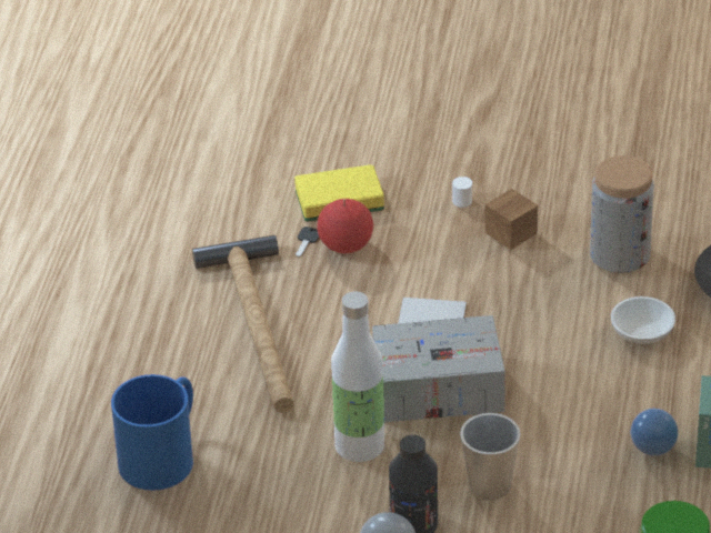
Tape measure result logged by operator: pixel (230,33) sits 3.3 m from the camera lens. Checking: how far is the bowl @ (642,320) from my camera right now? 2.9 m
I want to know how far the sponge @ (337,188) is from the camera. 3.04 m
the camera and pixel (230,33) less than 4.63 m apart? yes
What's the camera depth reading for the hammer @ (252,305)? 2.9 m
